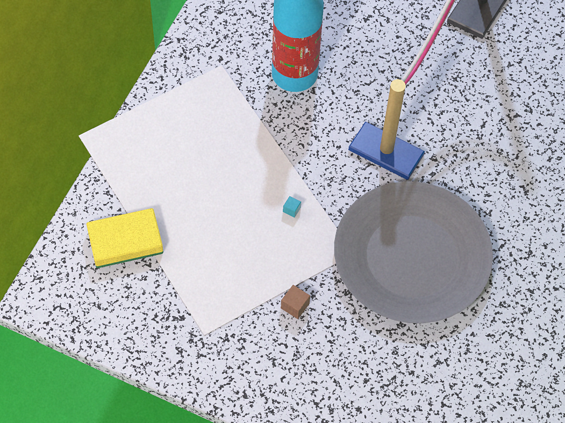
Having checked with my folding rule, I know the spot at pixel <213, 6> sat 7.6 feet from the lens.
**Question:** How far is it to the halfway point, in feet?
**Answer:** 3.8 feet

